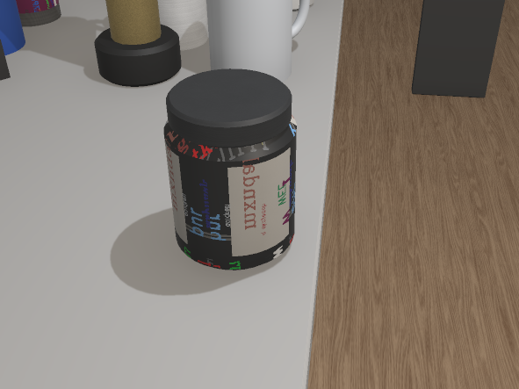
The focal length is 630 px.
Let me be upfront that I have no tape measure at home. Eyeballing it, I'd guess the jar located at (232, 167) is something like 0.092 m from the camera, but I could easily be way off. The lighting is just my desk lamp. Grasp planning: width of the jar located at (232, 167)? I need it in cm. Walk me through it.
Depth ≈ 34.1 cm
Edges: (168, 169), (295, 169)
Size in the image = 295 - 168 = 127 px
Actual size = depth × size in the image / focal length = 34.1 × 127 / 630 = 6.9 cm
